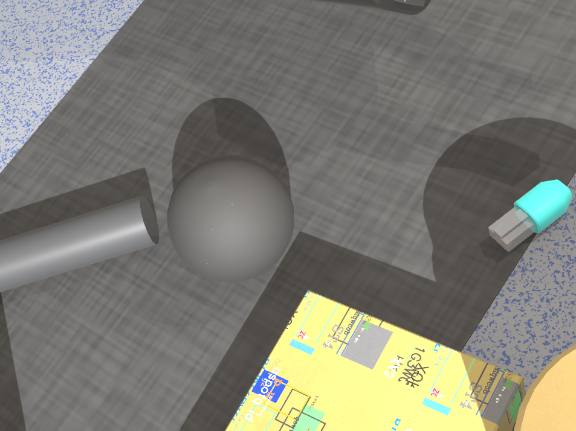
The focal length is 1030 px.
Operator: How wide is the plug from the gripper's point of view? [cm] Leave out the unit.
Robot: 1.6
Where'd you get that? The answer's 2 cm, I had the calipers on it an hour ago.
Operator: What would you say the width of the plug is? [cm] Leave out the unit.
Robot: 2
